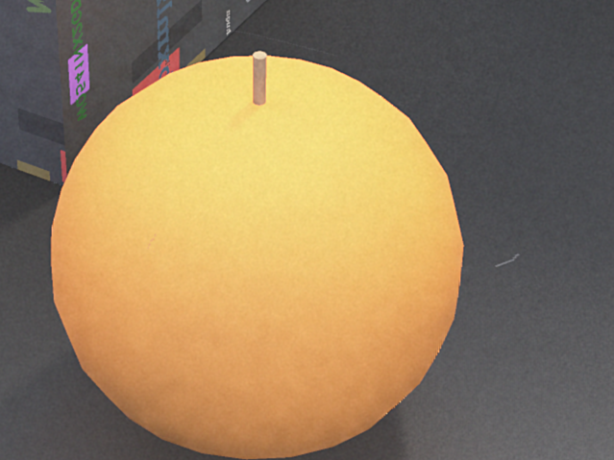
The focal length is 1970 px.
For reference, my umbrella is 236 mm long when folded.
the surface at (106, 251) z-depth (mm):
356
